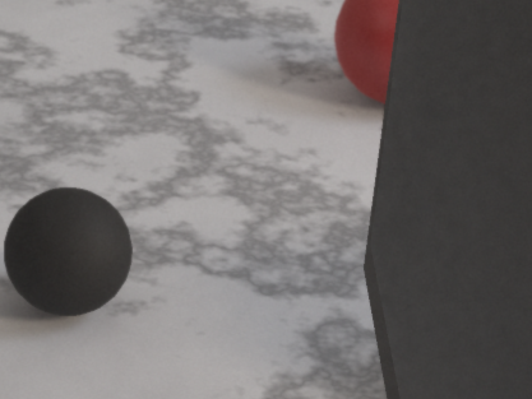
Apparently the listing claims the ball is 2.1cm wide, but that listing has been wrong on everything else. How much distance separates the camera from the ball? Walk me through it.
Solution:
Physical size ≈ 3.9 cm
Edge pixels: (4, 251), (132, 251)
Apparent size = 132 - 4 = 128 px
Focal length ≈ 1620 px
Distance = focal length · physical size / apparent size = 1620 · 3.9 / 128 = 49.4 cm
